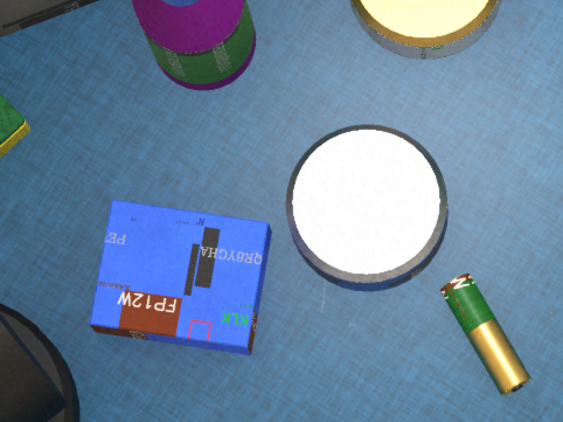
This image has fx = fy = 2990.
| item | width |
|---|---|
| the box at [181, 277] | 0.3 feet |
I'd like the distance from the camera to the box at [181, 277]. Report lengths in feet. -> ~5.5 feet
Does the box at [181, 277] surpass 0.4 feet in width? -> No
